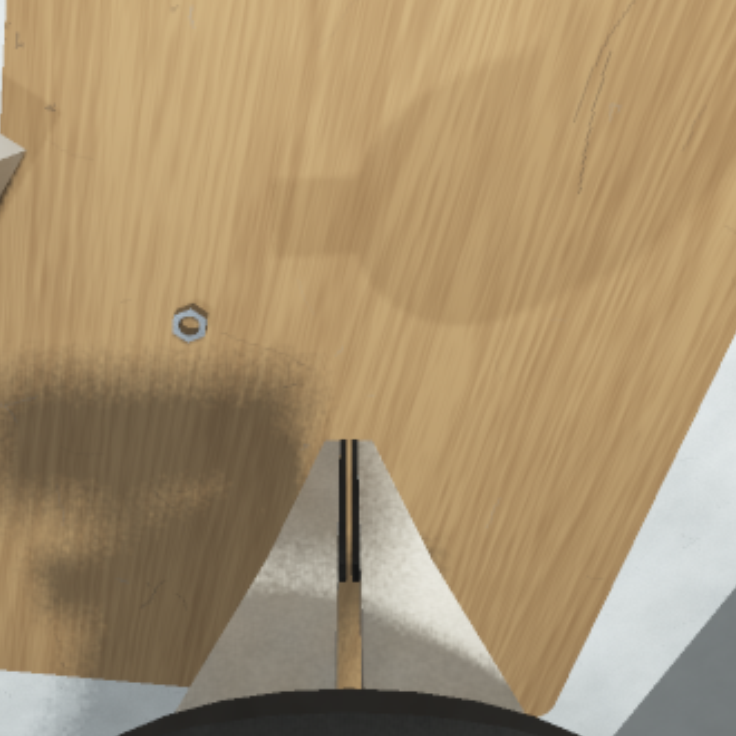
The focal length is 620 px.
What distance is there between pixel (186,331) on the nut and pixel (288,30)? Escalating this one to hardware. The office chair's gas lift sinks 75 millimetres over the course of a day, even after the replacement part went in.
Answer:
92 millimetres
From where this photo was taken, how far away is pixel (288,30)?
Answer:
150 millimetres
